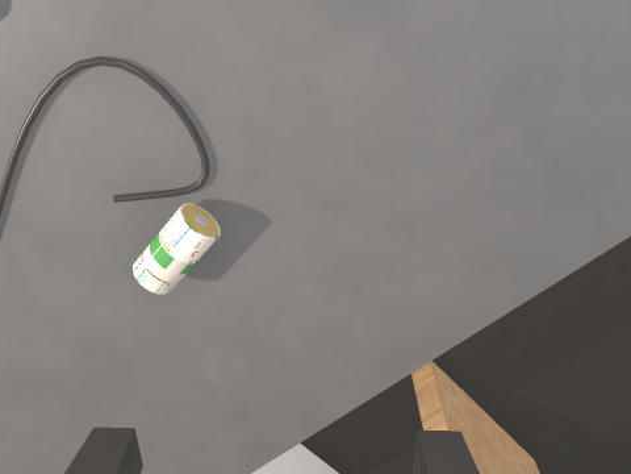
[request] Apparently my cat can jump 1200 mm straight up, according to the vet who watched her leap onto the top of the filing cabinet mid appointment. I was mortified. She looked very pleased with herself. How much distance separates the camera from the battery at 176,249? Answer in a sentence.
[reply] The camera is separated from the battery at 176,249 by 354 mm.
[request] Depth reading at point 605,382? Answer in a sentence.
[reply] Measured from the camera, point 605,382 is 1501 mm away.
